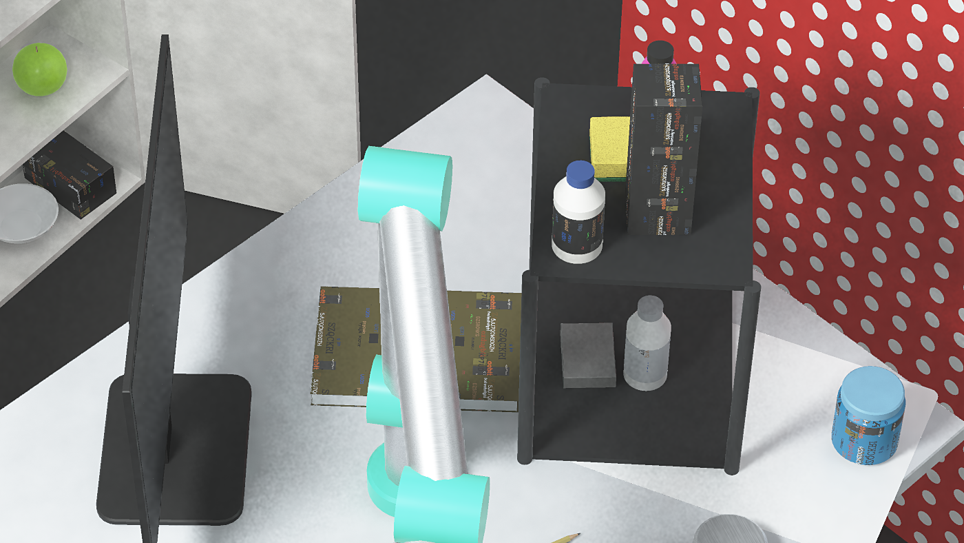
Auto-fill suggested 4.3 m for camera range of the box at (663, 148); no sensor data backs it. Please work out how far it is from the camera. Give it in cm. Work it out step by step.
Real size ≈ 7.6 cm
Endpoints: (628, 146), (698, 151)
Size in the image = √((698 - 628)² + (151 - 146)²) = 70 px
Focal length ≈ 2930 px
Depth = focal length · real size / size in the image = 2930 · 7.6 / 70 = 318.1 cm
